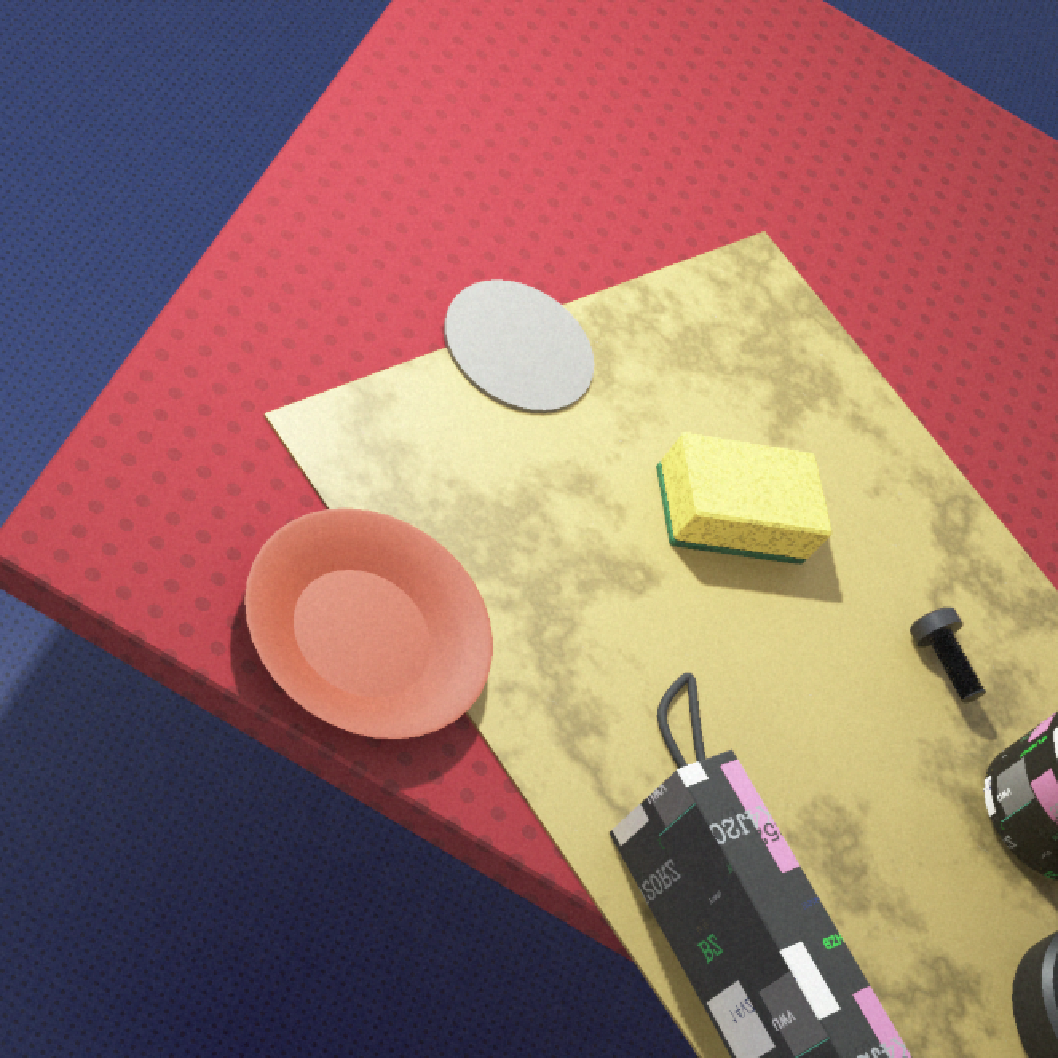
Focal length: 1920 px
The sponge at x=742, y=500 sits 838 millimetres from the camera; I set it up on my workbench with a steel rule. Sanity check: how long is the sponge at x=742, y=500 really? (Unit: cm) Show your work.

Depth ≈ 83.8 cm (given)
Edges: (660, 486), (827, 510)
Span in pixels = √((827 - 660)² + (510 - 486)²) = 169 px
Real span = depth × span in pixels / focal length = 83.8 × 169 / 1920 = 7.4 cm
